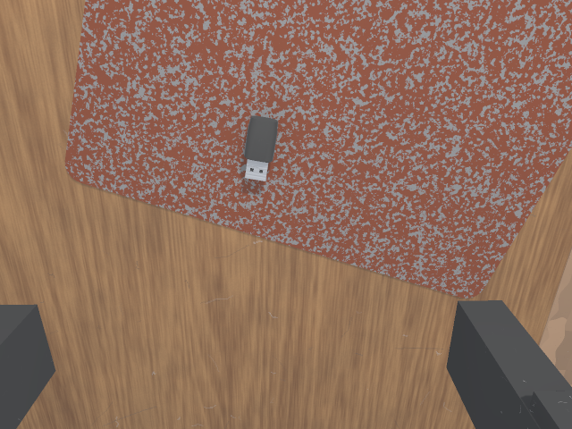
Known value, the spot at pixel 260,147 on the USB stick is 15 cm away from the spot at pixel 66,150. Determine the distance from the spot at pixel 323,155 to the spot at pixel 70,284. 24.9 cm
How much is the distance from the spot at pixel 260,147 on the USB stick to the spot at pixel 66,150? 15 cm
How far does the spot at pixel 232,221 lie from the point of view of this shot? 35.1 cm
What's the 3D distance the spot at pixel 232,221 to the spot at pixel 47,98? 16.3 cm
